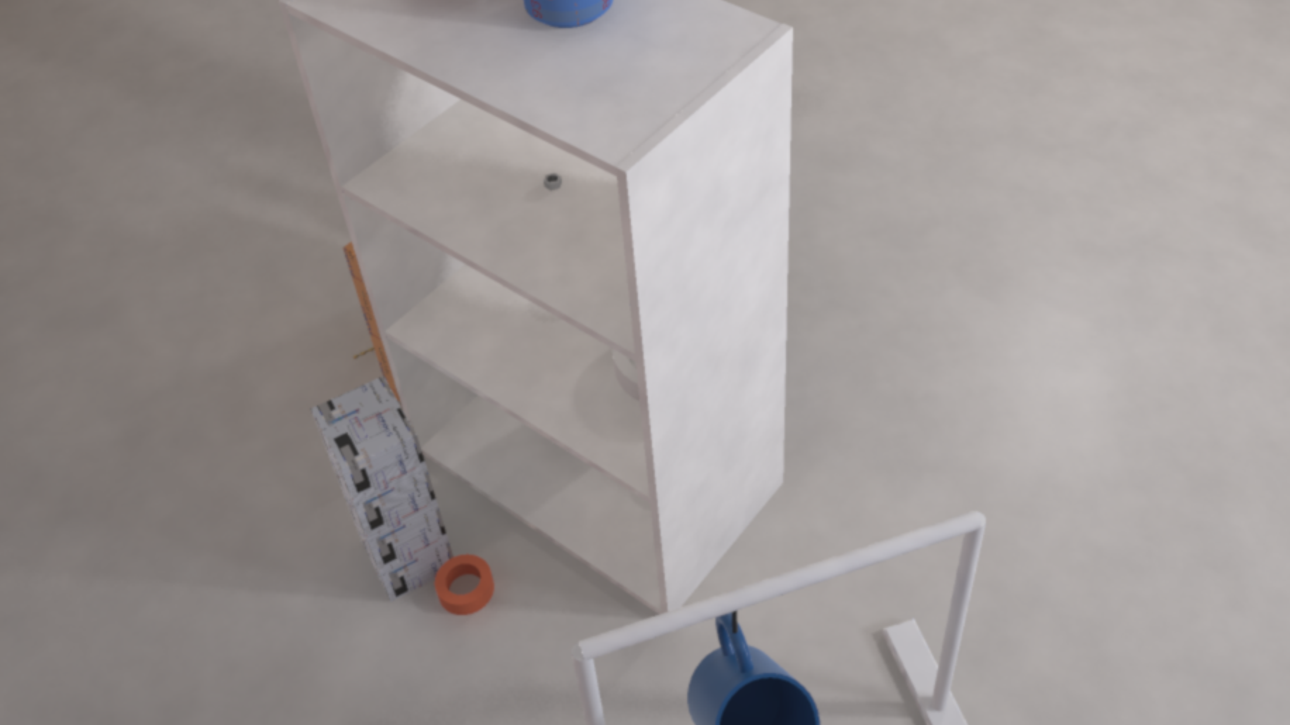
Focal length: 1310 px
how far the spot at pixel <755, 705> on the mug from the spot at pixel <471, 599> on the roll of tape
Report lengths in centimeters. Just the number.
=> 32.7
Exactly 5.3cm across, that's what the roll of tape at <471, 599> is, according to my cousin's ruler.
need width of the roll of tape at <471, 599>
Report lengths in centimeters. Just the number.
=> 5.3
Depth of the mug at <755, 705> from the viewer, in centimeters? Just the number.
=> 97.3
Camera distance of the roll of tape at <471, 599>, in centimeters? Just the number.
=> 118.4
